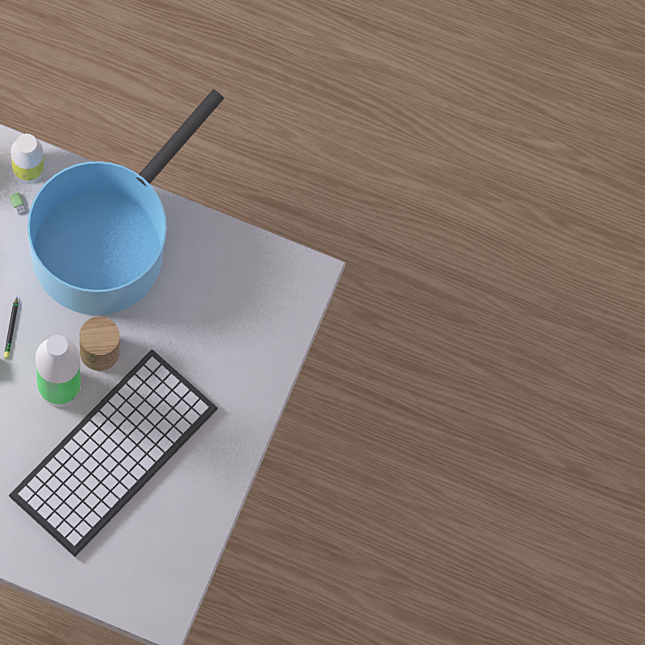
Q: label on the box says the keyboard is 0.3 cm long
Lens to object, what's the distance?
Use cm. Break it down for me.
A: 0.3 cm can't be right, so I'll go by the picture.
Actual span ≈ 29.9 cm
Endpoints: (42, 525), (184, 378)
Span in the image = √((184 - 42)² + (525 - 378)²) = 204 px
Focal length ≈ 2810 px
Depth = focal length × actual span / span in the image = 2810 × 29.9 / 204 = 411.9 cm
